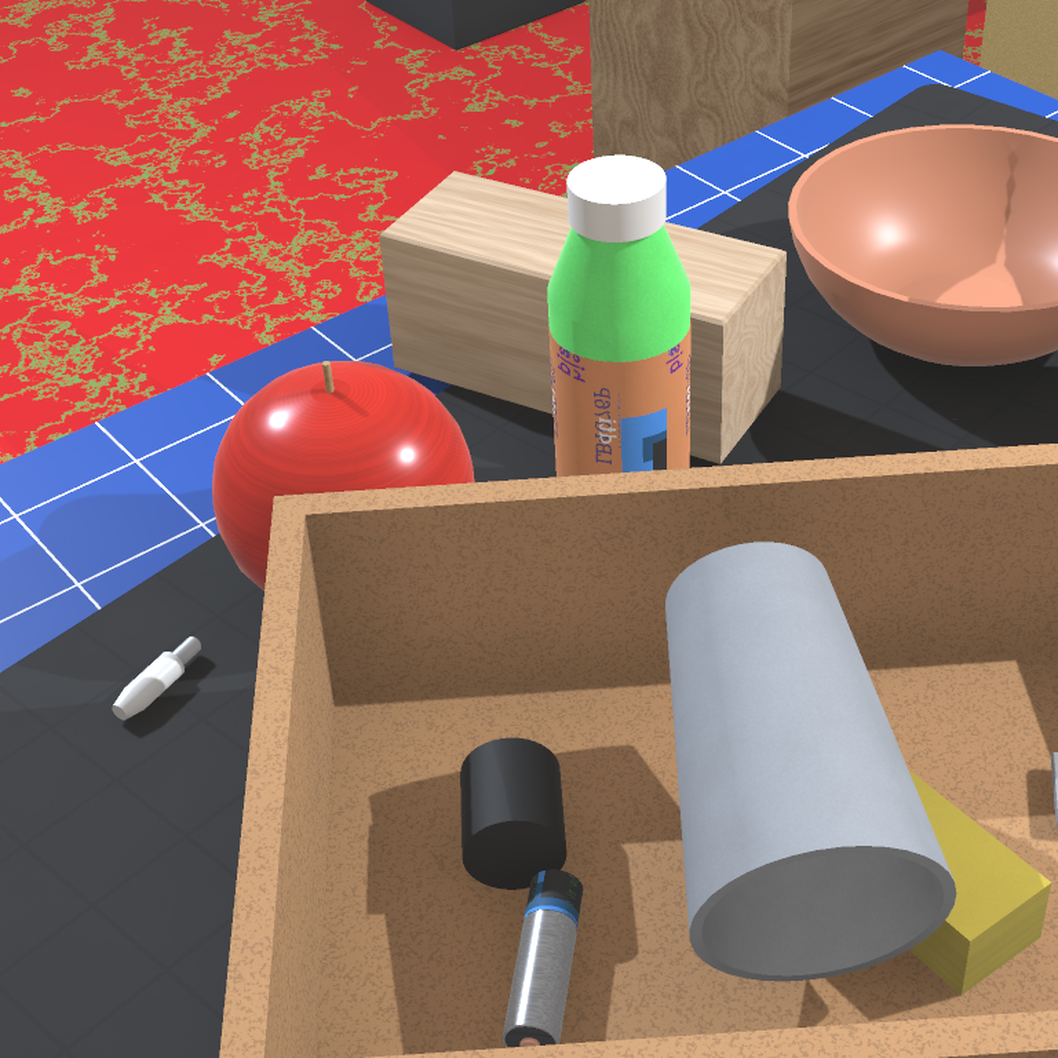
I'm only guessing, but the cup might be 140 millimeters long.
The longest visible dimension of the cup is 112 millimeters.
